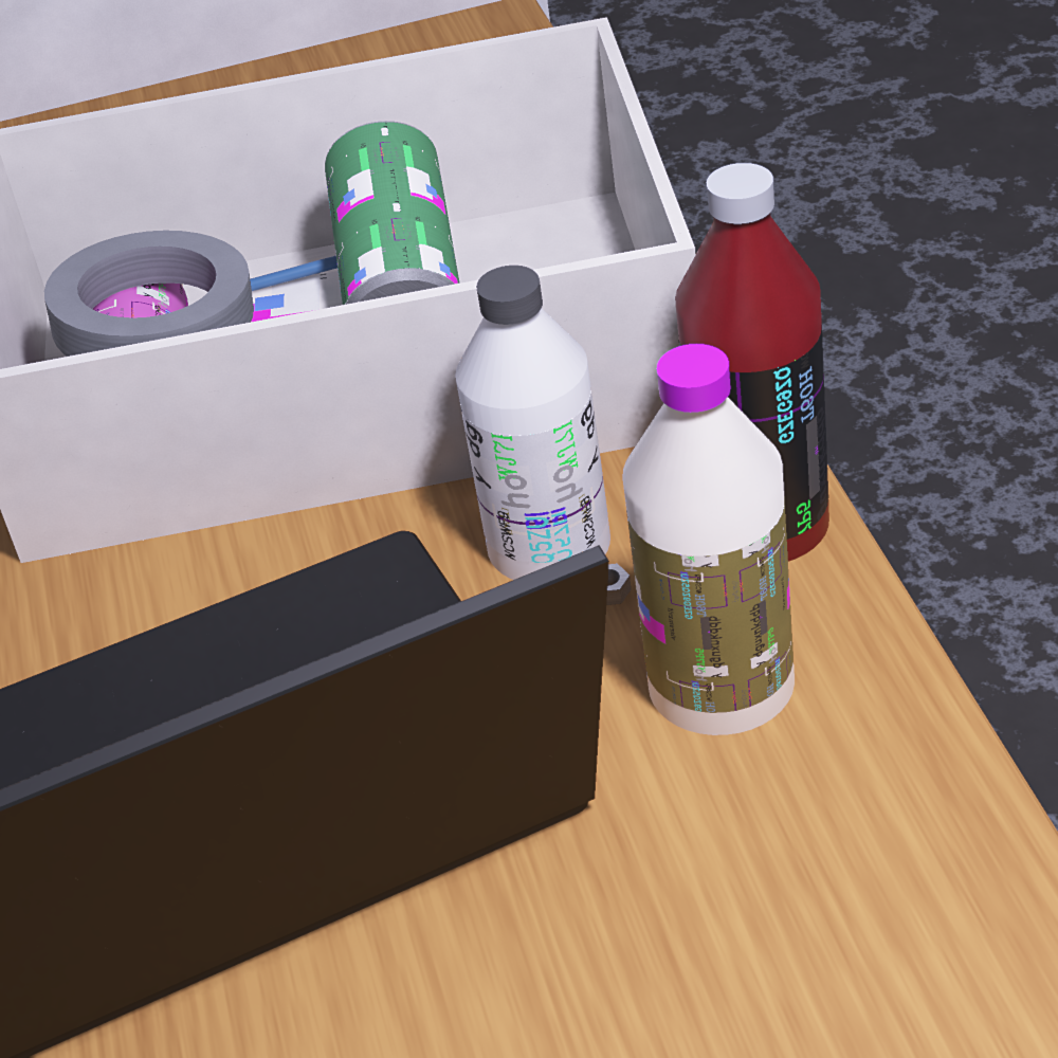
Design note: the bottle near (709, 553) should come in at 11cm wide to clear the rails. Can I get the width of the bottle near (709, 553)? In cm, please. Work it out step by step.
Distance from the camera ≈ 91.2 cm
Opposite edges: (630, 548), (785, 530)
Span in pixels = √((785 - 630)² + (548 - 530)²) = 156 px
Focal length ≈ 2080 px
True span = distance from the camera · span in pixels / focal length = 91.2 · 156 / 2080 = 6.8 cm
